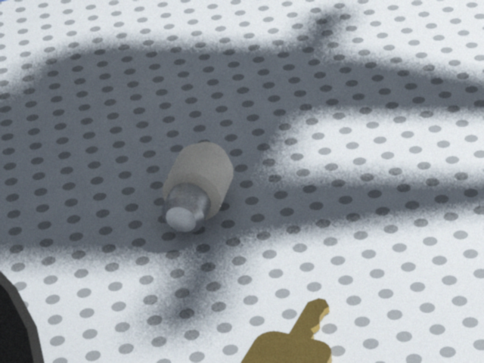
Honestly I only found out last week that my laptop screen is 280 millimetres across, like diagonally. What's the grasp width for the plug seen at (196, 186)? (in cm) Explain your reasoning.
Distance ≈ 50.6 cm
Opposite edges: (168, 173), (223, 200)
Size in the image = √((223 - 168)² + (200 - 173)²) = 61 px
Focal length ≈ 1370 px
Real size = distance × size in the image / focal length = 50.6 × 61 / 1370 = 2.3 cm
